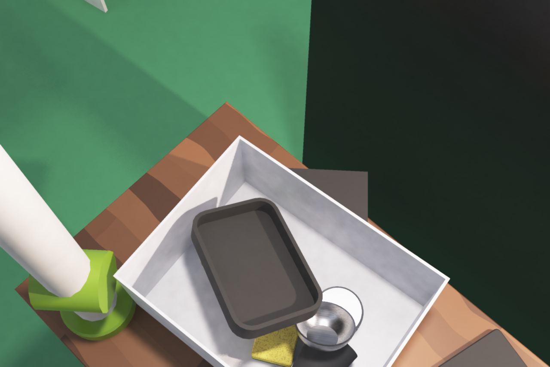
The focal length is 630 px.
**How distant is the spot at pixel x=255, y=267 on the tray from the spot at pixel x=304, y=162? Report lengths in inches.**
38.5 in

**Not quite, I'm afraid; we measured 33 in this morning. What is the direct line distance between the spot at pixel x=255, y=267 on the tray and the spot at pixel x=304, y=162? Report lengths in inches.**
33 in

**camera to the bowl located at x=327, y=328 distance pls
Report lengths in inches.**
33.5 in

